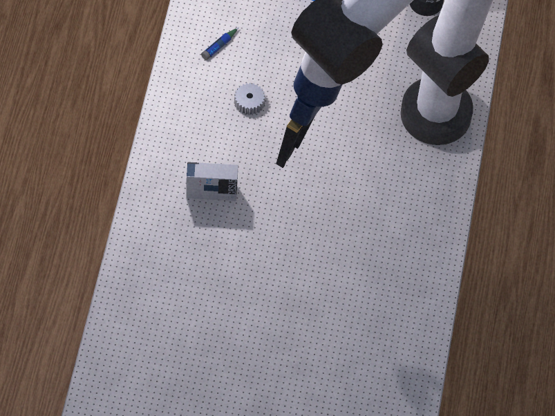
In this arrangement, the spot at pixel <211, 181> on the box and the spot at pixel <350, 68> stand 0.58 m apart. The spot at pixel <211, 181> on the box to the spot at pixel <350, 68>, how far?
0.58 m.

